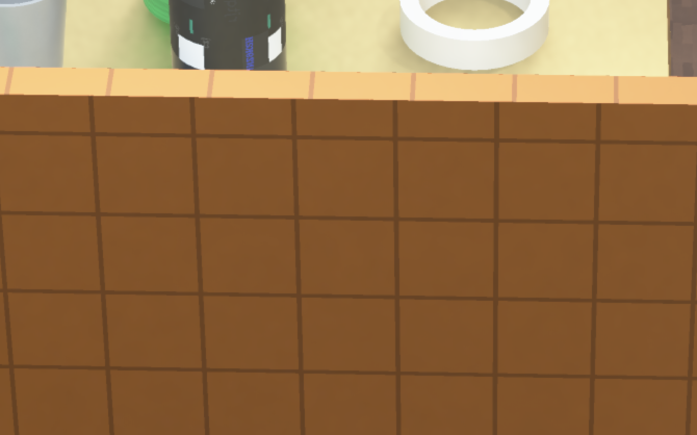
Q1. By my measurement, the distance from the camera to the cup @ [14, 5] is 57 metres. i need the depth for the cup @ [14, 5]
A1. About 2.74 metres, going by the photo. Is 57 metres a typo?

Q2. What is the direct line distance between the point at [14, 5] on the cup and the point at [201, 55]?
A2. 0.13 metres

